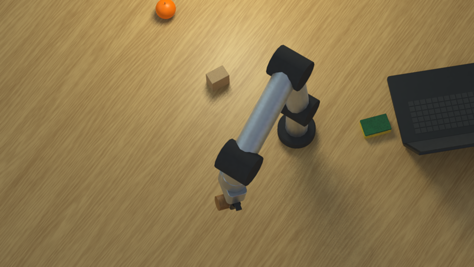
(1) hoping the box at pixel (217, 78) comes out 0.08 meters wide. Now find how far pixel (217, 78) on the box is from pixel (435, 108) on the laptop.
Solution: 0.68 meters.
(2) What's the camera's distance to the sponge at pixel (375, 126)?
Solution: 3.61 meters.
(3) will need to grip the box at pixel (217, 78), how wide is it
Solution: 0.07 meters.
